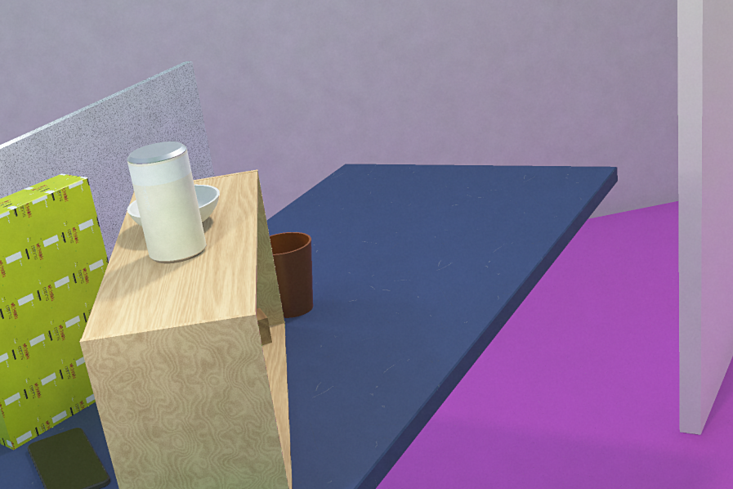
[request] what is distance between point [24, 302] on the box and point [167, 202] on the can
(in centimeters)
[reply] 27.9
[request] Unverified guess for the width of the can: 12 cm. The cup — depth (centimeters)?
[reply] 152
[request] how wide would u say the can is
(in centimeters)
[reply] 6.5
